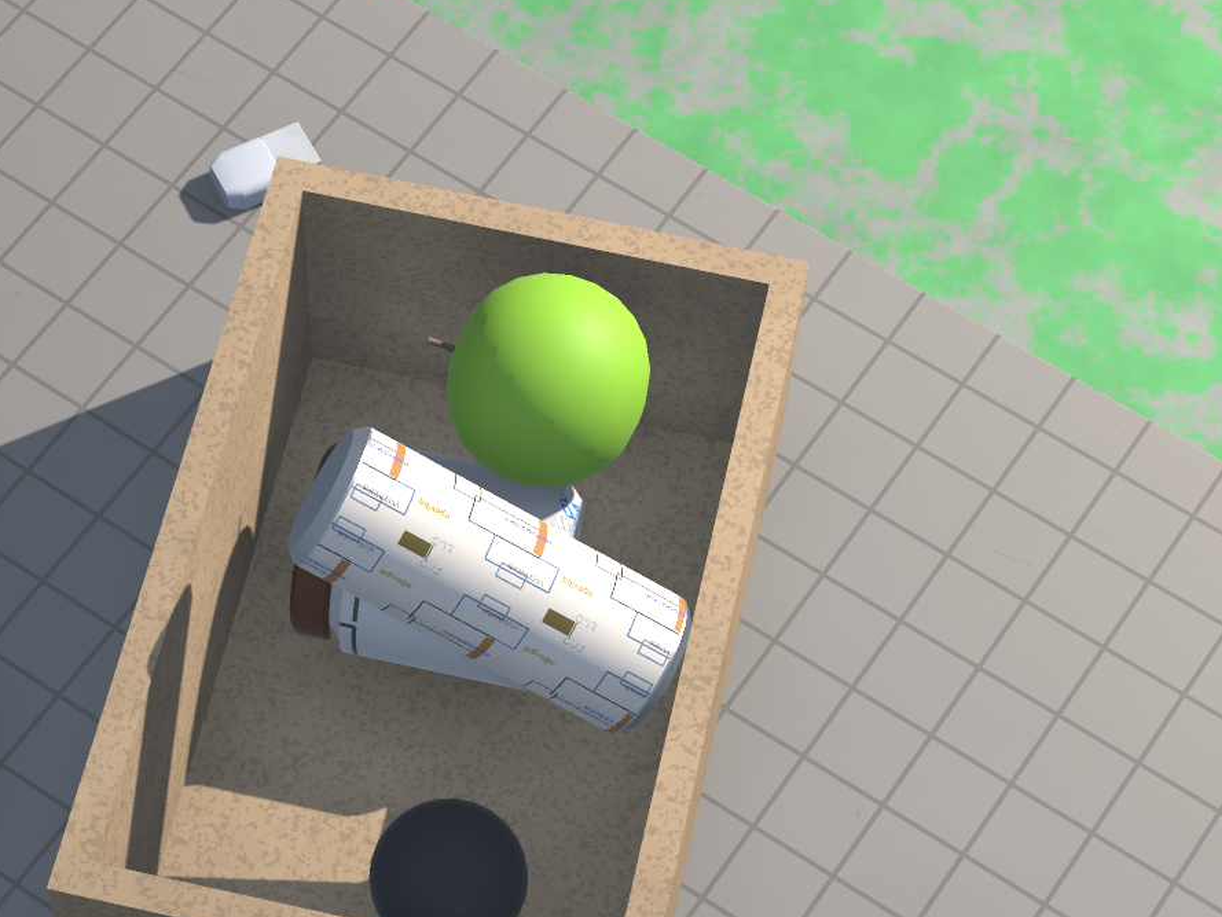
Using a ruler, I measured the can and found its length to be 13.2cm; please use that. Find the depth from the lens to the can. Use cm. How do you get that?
Real size = 13.2 cm (your figure)
Opposite edges: (312, 484), (671, 678)
Size in pixels = √((671 - 312)² + (678 - 484)²) = 408 px
Focal length ≈ 3510 px
Depth = focal length · real size / size in pixels = 3510 · 13.2 / 408 = 113.6 cm
